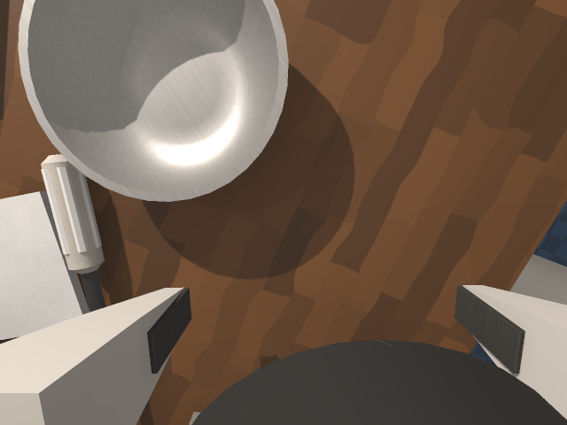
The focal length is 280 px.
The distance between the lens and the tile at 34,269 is 12.5 cm.
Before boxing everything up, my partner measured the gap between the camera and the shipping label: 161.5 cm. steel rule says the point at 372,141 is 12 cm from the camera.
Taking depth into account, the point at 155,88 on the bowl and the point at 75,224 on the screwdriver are 6.4 cm apart.
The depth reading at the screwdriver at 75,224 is 11.5 cm.
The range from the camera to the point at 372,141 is 12 cm.
